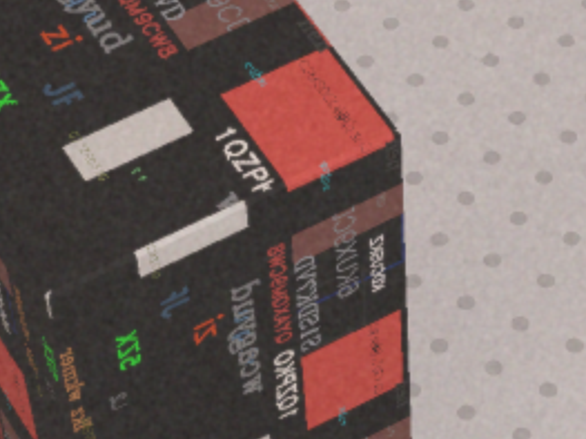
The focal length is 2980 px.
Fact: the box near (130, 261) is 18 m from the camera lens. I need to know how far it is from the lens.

It looks closer to 18.5 in, so I'd double-check that 18 m.

